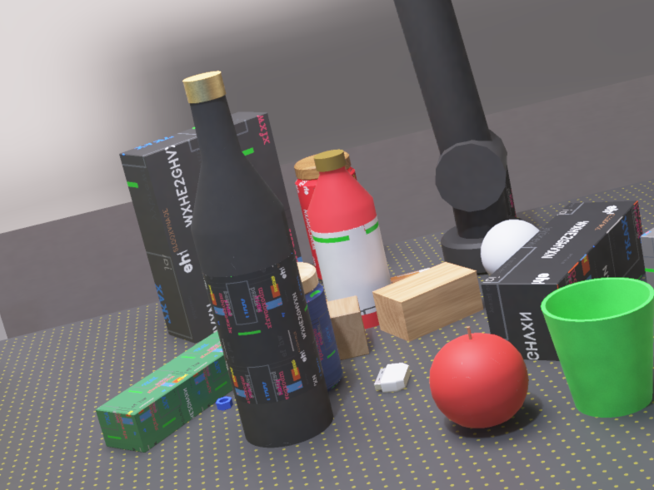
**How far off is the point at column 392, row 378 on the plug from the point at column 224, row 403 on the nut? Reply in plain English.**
The distance is about 15.4 cm.

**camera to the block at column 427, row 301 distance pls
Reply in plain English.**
111.3 cm or so.

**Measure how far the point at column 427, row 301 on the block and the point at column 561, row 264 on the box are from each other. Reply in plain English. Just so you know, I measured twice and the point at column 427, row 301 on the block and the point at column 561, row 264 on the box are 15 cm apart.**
Using the given value, 15 cm.

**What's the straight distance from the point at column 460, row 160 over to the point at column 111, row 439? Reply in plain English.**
It comes to 45.3 cm.

